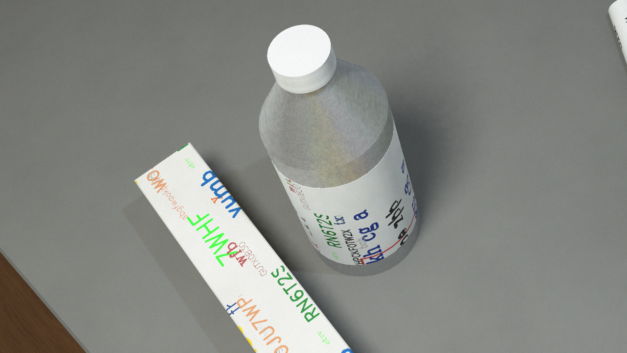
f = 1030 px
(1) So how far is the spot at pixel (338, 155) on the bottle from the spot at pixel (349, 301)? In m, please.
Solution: Straight line: 0.126 meters.
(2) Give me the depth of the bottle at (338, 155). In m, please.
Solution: I'd estimate 0.492 meters.
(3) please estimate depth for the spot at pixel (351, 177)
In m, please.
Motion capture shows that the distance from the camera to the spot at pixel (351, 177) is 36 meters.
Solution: 36 meters can't be right. It looks like about 0.505 meters.
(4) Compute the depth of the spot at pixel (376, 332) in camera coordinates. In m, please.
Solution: Around 0.574 meters.
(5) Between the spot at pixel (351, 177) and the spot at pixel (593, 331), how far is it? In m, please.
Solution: That's roughly 0.159 meters.
